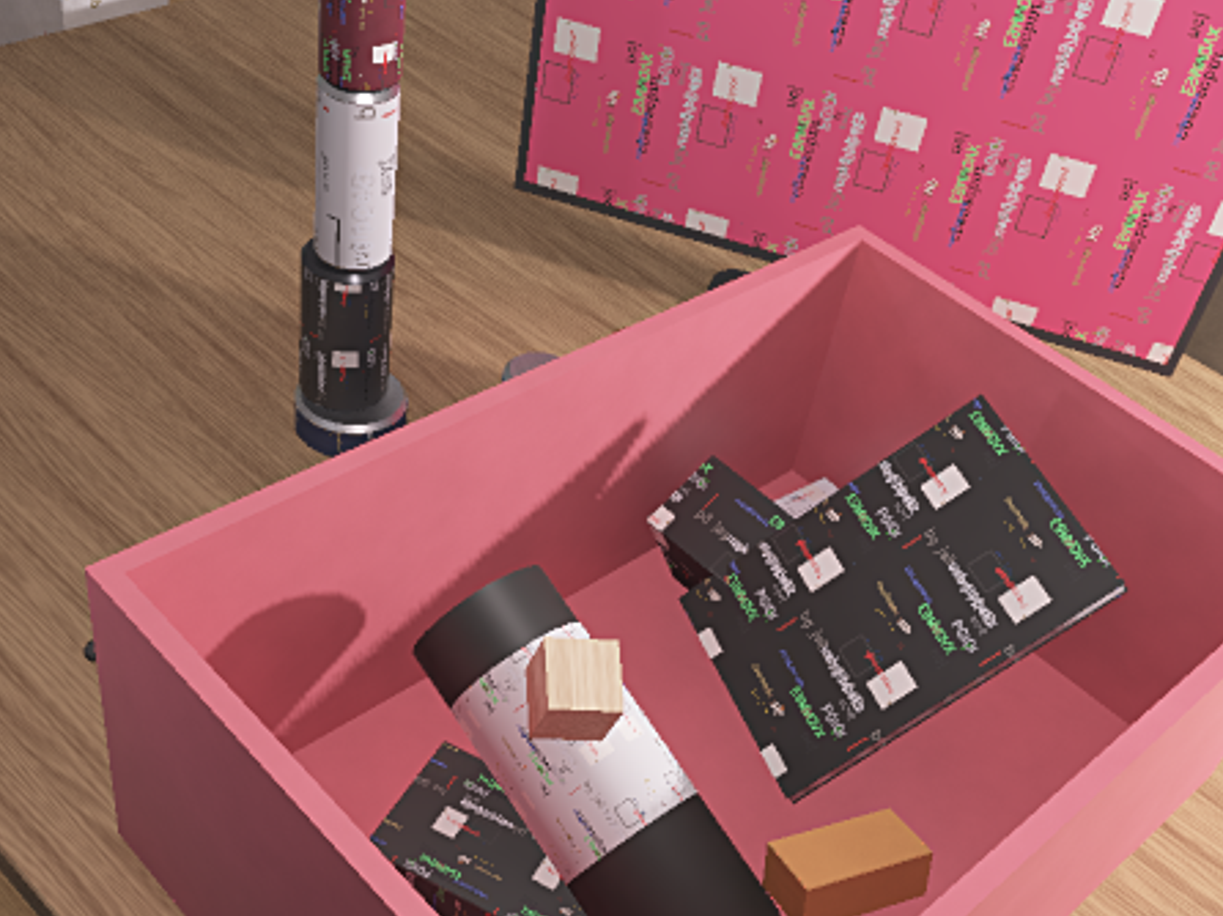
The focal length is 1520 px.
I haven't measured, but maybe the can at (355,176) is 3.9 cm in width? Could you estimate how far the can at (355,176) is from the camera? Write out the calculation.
Physical span: about 5.0 cm
Opposite edges: (316, 172), (393, 172)
Span in the image = 393 - 316 = 77 px
Distance = focal length * physical span / span in the image = 1520 * 5.0 / 77 = 98.7 cm
